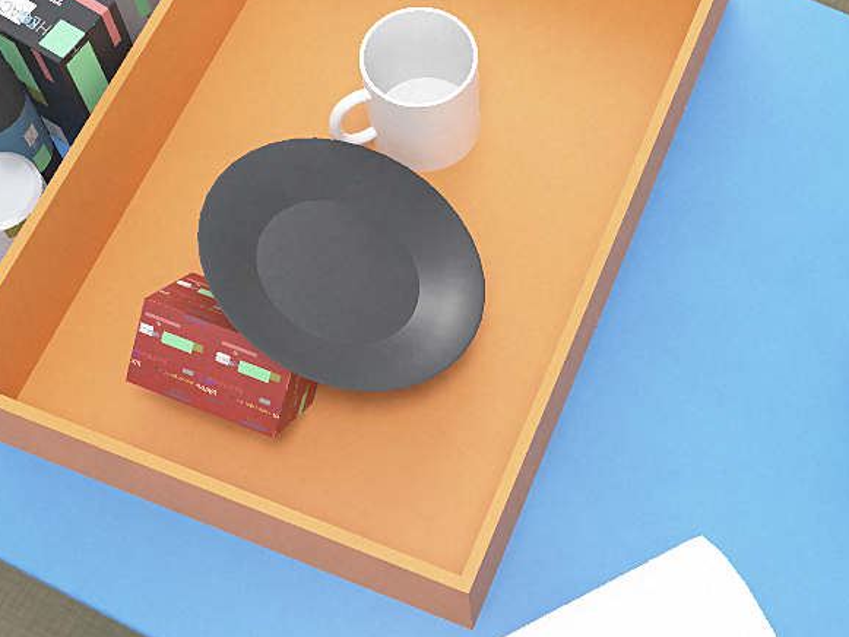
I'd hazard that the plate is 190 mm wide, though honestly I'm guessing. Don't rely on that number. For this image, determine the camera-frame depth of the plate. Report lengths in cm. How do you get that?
Physical size ≈ 22.3 cm
Edges: (237, 160), (446, 369)
Apparent size = √((446 − 237)² + (369 − 160)²) = 296 px
Focal length ≈ 1490 px
Distance from the camera = focal length × physical size ÷ apparent size = 1490 × 22.3 ÷ 296 = 112.3 cm
